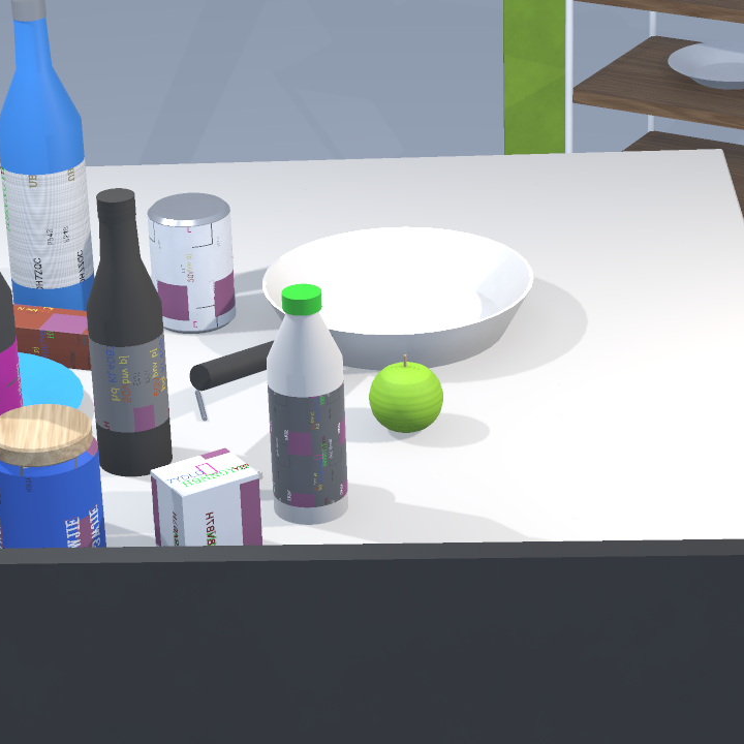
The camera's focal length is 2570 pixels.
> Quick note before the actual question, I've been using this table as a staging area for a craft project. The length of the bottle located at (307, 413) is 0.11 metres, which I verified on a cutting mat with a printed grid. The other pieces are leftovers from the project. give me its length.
0.11 metres.
